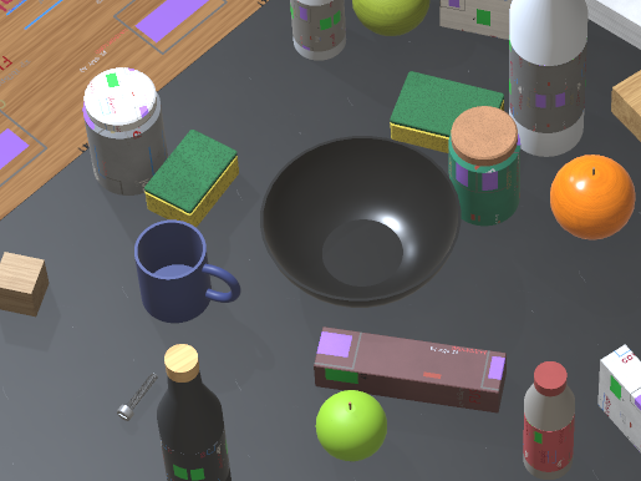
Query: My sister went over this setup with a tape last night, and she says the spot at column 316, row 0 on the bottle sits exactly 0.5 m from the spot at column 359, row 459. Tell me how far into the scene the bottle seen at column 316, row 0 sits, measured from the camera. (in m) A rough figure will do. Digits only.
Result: 3.2
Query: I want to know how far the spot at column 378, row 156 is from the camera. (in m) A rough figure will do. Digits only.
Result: 3.2
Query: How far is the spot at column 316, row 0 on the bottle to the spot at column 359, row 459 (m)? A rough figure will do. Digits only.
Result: 0.5
